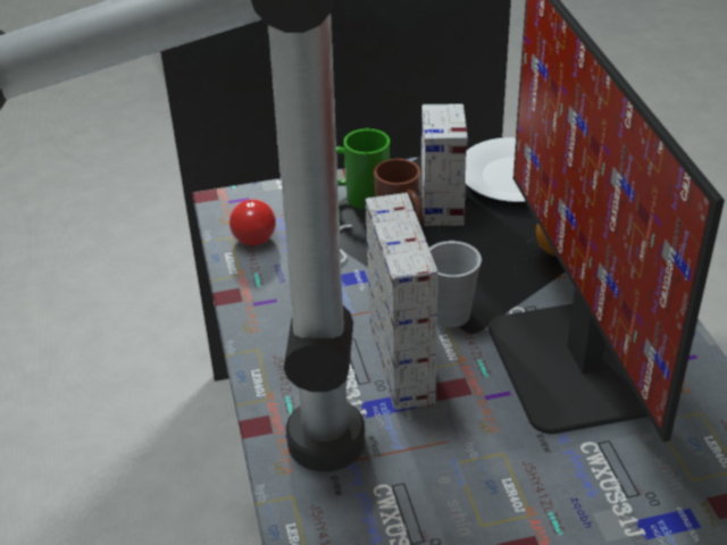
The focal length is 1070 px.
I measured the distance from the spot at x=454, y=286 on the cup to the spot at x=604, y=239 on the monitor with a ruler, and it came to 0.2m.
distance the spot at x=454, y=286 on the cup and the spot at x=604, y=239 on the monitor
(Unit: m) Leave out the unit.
0.2
